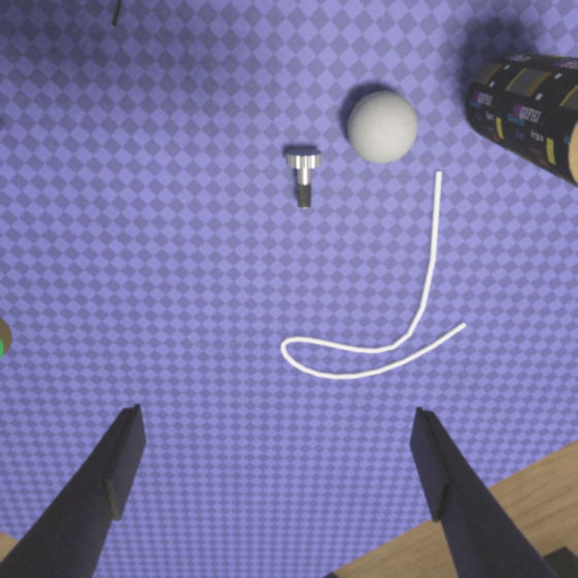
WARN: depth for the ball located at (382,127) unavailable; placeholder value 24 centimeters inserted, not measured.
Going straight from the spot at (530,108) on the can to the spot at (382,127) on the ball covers 8 centimeters.
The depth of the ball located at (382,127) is 28 centimeters.
